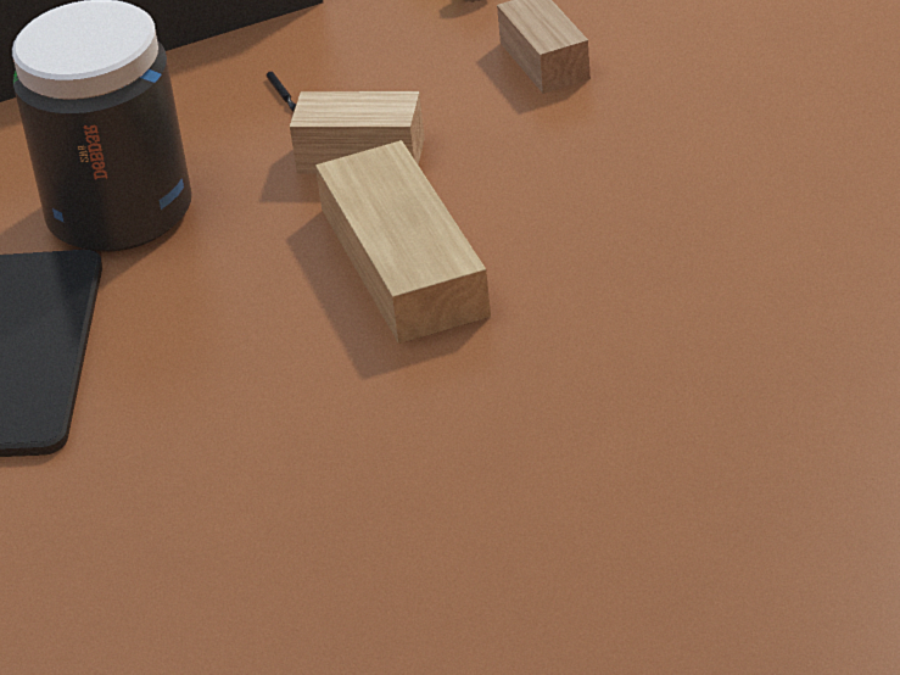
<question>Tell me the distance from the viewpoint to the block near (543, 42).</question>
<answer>Approximately 1270 mm.</answer>
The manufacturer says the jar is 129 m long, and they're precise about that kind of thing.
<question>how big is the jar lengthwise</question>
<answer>129 m can't be right. It looks like about 129 mm.</answer>
